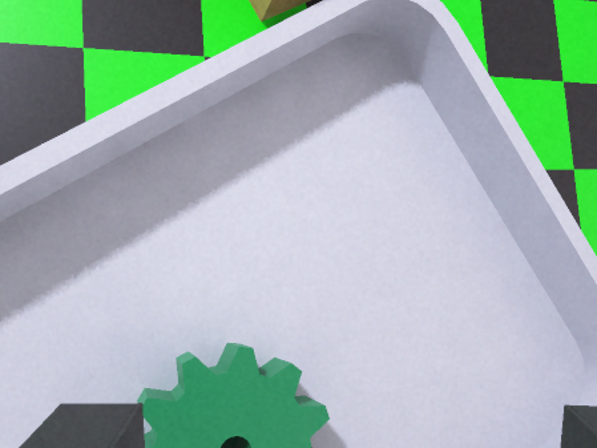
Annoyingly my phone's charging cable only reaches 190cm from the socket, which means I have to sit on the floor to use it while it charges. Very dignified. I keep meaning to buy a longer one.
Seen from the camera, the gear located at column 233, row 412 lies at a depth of 13.4cm.
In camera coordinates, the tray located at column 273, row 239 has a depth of 16.2cm.
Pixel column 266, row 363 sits 15.5cm from the camera.
